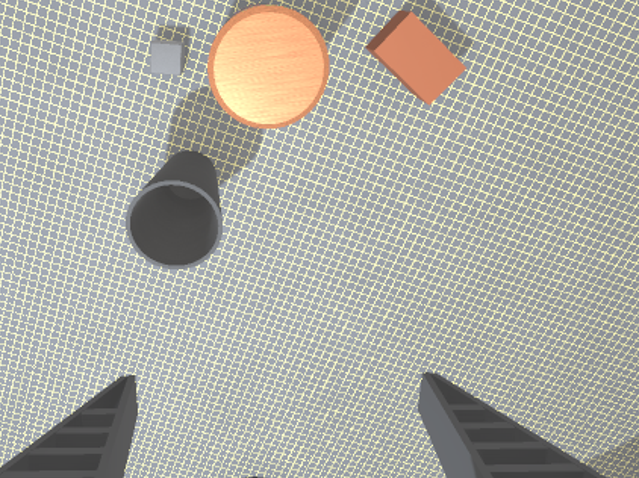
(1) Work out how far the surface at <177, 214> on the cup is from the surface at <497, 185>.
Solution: roughly 27.6 cm
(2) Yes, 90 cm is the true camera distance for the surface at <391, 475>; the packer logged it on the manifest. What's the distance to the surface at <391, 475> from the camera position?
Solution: 90 cm
